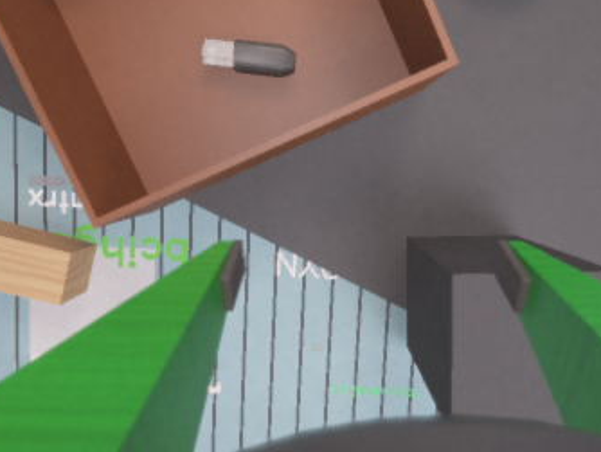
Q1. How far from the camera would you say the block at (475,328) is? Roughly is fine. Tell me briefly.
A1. 16 cm from the camera.

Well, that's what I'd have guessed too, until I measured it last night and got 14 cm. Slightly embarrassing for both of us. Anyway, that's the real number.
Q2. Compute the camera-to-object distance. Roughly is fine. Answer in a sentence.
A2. No need to estimate: it's 14 cm.

